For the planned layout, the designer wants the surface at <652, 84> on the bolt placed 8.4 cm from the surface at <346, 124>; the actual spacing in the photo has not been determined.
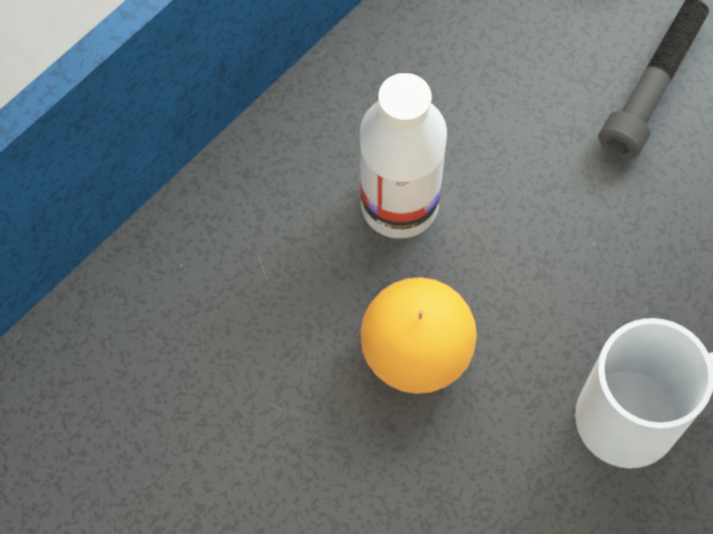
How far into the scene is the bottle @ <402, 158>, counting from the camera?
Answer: 80.4 cm.
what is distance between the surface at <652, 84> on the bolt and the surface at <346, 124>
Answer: 21.1 cm.
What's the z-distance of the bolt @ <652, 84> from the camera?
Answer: 91.8 cm.
